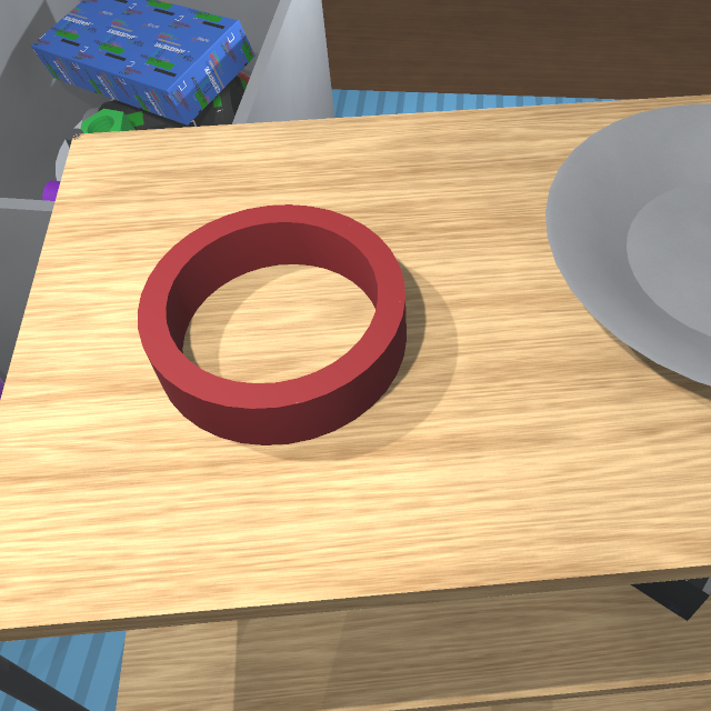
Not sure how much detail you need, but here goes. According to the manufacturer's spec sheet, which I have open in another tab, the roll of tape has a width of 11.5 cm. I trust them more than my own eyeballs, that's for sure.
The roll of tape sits 37.8 cm from the camera.
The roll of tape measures 11.5 cm across.
